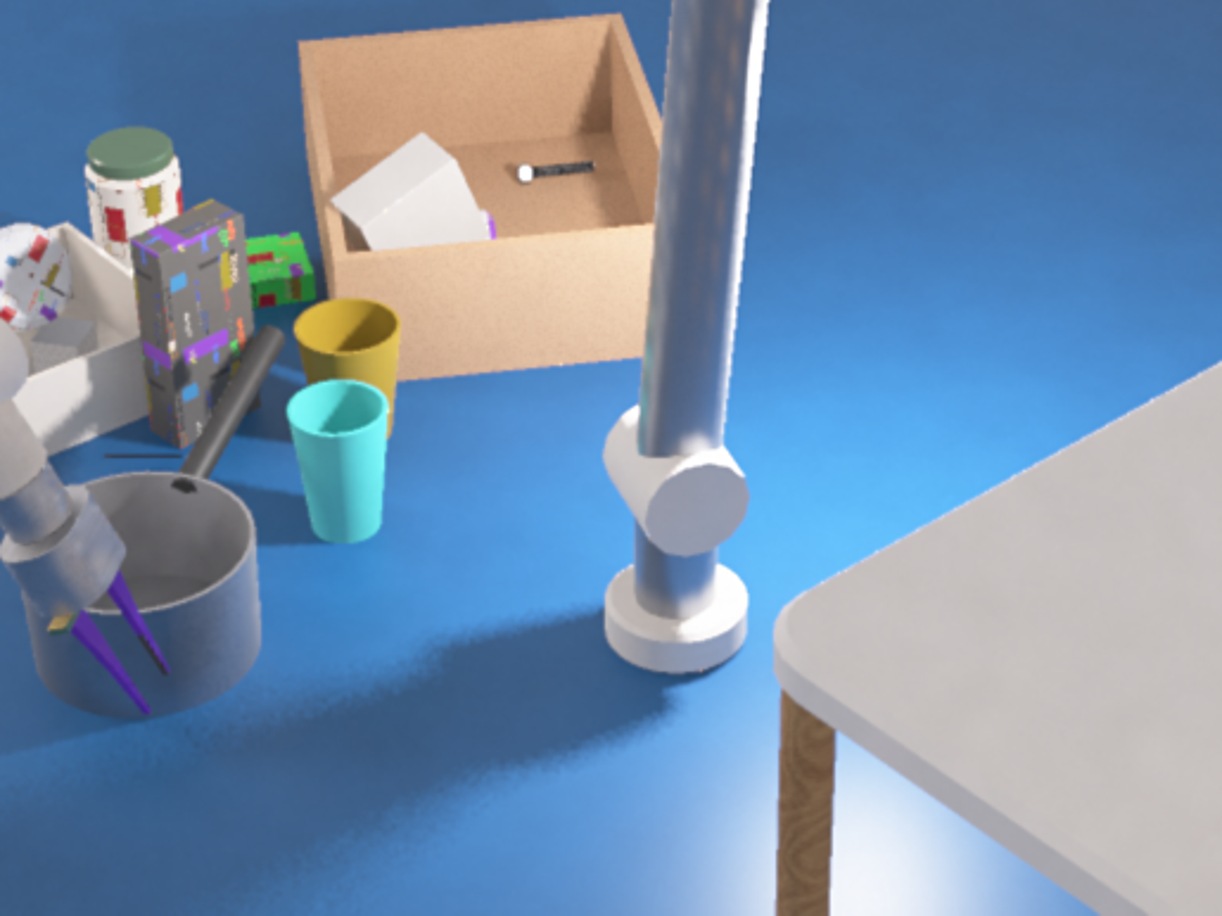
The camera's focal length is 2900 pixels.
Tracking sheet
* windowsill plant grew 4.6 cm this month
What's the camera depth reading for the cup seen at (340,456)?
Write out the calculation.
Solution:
Actual size ≈ 6.2 cm
Edges: (300, 461), (383, 461)
Size in the image = 383 − 300 = 83 px
Distance = focal length × actual size ÷ size in the image = 2900 × 6.2 ÷ 83 = 216.6 cm
